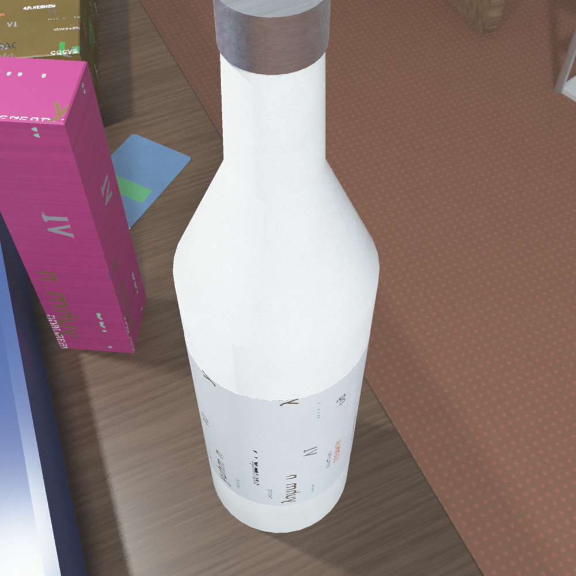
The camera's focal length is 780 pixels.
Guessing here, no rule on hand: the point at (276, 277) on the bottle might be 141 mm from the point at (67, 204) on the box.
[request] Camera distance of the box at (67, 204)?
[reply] Close to 372 mm.
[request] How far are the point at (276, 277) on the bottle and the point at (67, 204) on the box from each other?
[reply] I'd say 162 mm.
